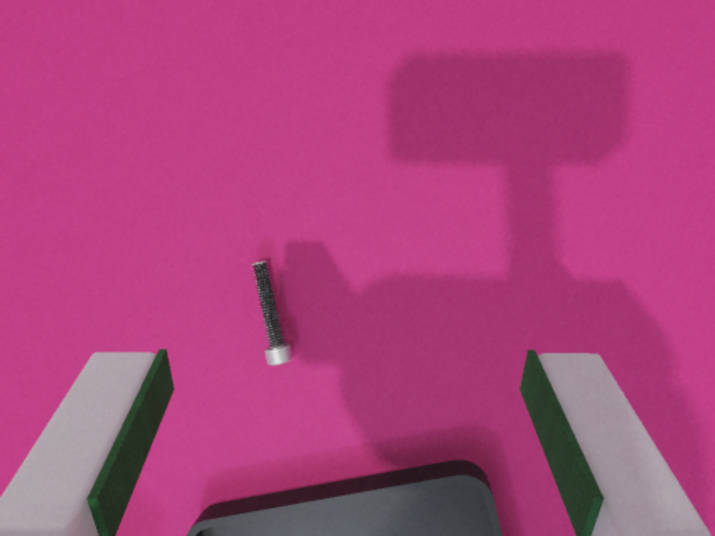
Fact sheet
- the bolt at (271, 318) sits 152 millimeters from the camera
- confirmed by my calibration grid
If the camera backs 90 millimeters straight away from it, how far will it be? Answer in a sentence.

Going by the figure you gave, it's 242 millimeters.

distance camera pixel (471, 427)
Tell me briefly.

154 millimeters.

